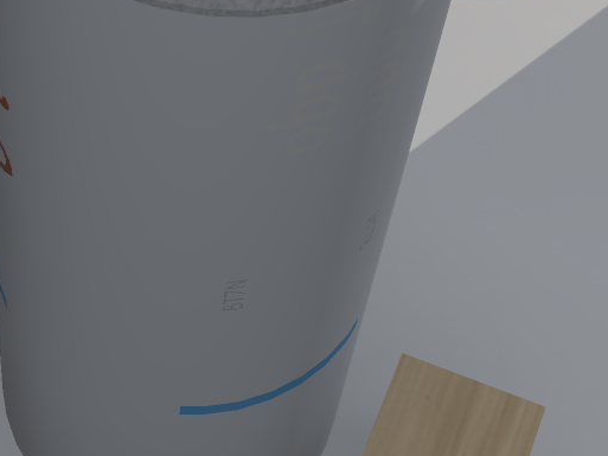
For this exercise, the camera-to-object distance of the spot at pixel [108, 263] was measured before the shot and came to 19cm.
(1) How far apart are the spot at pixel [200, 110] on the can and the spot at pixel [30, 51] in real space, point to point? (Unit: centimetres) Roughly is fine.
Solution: 2
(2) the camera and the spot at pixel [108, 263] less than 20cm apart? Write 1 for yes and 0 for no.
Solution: 1
